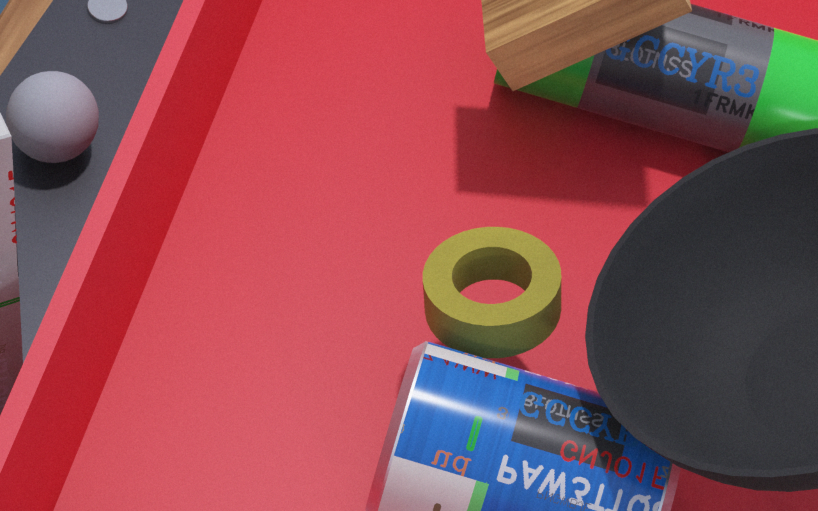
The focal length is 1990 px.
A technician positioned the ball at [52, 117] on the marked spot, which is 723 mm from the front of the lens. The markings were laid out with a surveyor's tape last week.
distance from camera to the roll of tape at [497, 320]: 662 mm
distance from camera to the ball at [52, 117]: 723 mm
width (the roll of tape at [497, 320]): 46 mm
